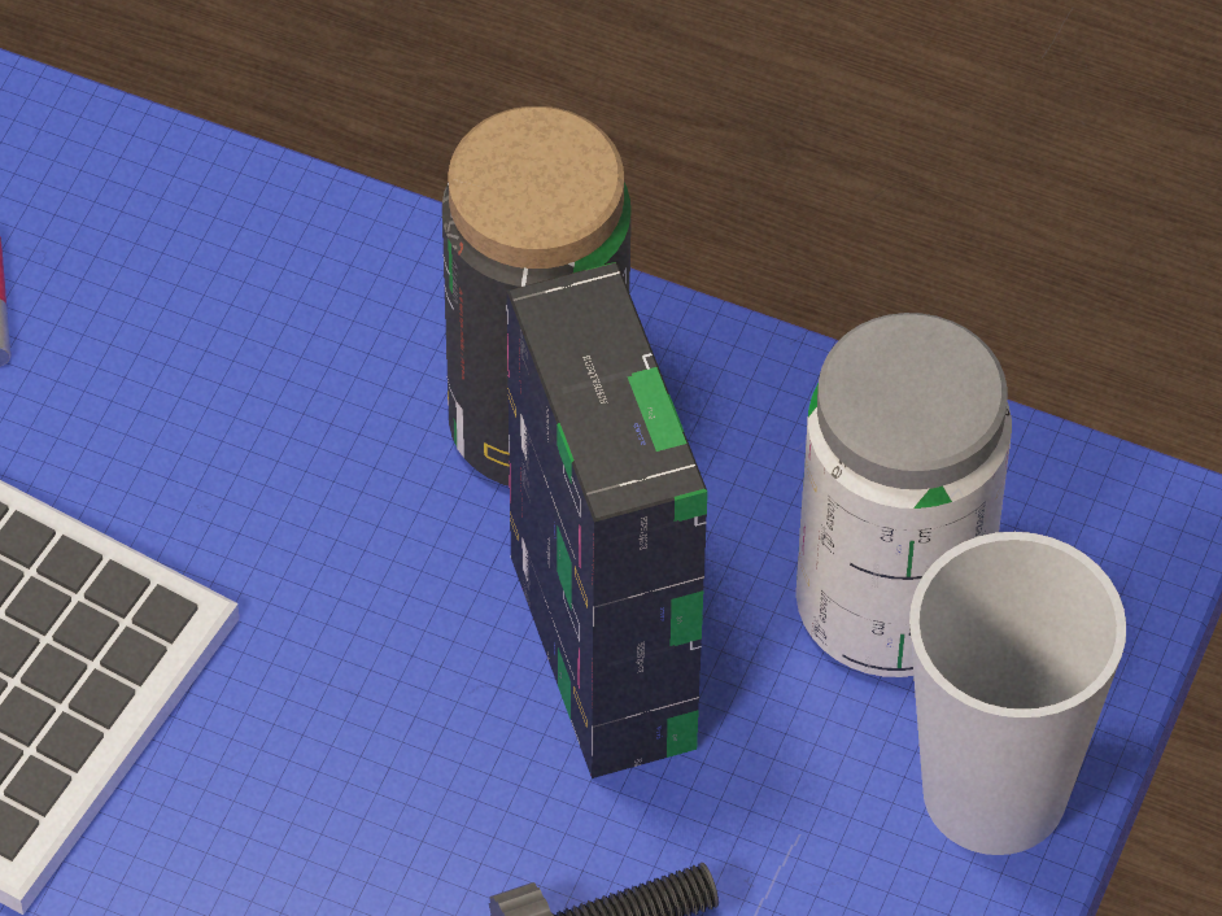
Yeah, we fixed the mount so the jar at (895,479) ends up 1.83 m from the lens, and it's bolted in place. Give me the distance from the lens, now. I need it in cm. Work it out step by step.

Depth ≈ 183.0 cm (your figure)
There's nothing to calculate: the depth is 183.0 cm.
